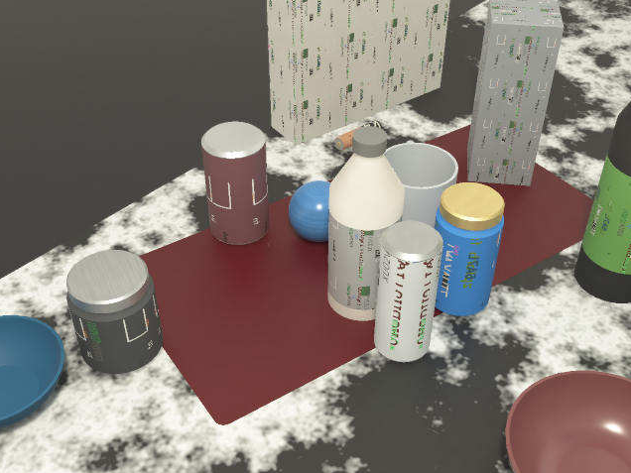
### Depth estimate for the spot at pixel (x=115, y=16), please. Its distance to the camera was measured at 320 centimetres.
320 centimetres

